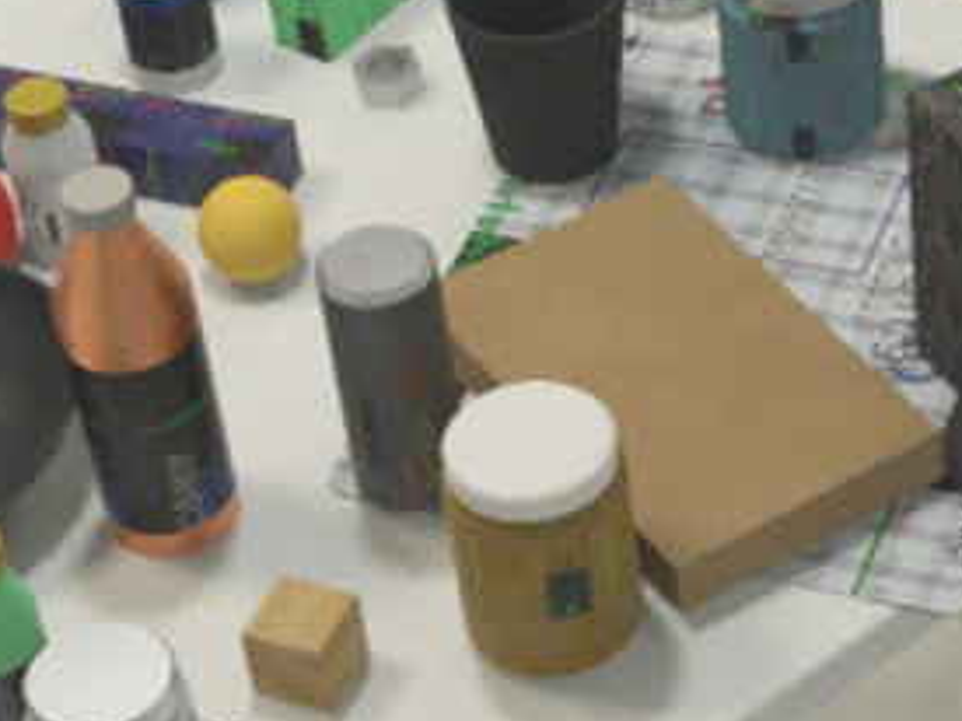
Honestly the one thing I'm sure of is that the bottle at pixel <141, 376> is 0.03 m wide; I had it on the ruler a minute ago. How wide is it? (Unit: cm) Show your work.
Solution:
Physical span ≈ 3.0 cm, as given
Answer: 3.0 cm
